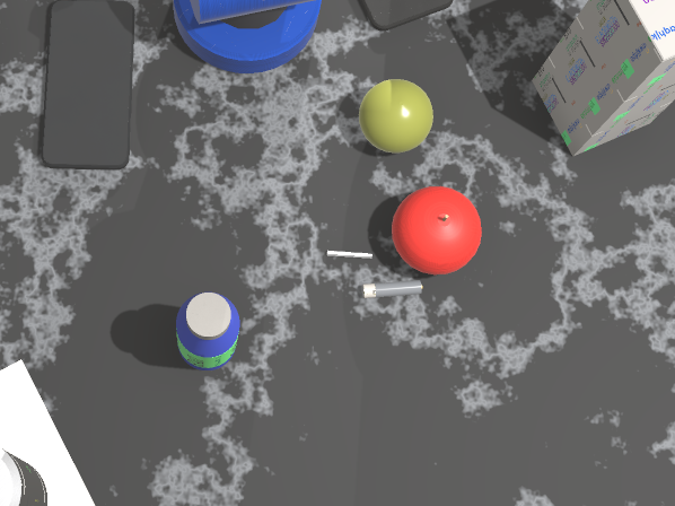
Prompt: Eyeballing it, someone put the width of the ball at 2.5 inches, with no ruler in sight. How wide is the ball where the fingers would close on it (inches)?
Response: 2.2 inches

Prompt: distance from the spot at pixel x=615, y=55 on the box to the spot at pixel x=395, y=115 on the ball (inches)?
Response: 6.5 inches

